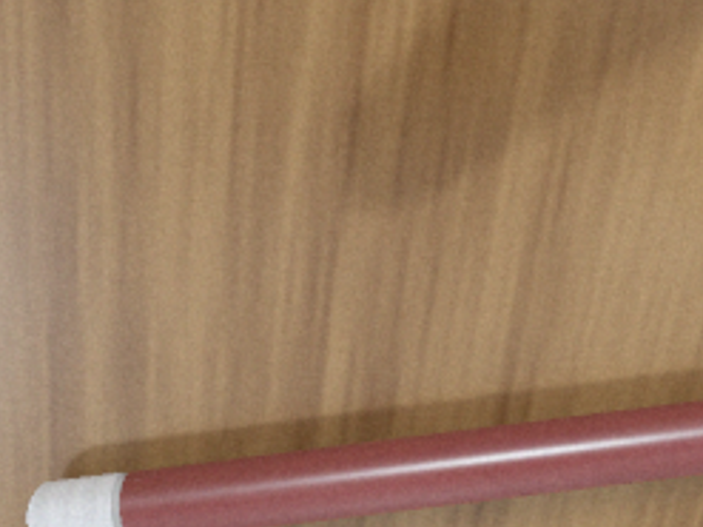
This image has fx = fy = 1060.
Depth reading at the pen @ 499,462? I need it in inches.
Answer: Around 4.4 in
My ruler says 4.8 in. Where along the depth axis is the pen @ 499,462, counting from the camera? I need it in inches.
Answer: 4.8 in
